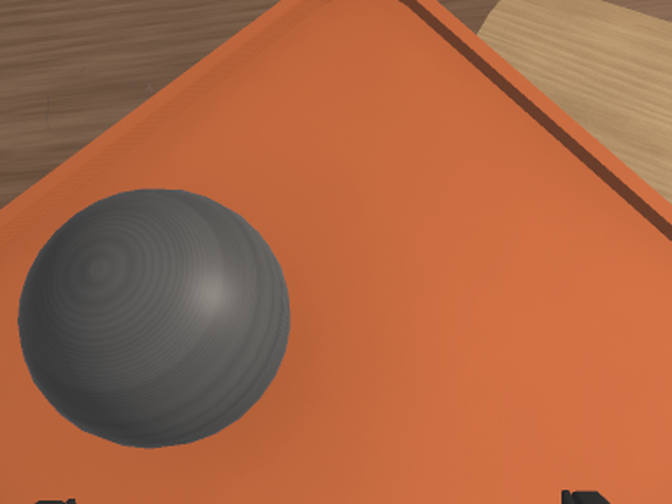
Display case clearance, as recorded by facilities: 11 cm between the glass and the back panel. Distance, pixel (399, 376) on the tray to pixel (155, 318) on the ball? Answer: Approximately 7 cm.
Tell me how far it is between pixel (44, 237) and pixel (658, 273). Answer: Approximately 16 cm.
